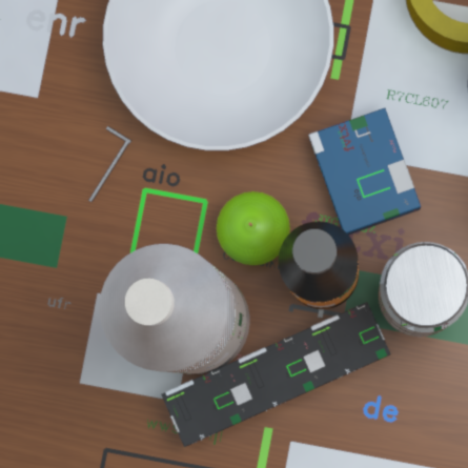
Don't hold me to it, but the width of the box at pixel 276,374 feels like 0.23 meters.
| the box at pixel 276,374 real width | 0.047 meters |
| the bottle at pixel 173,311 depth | 1.071 meters |
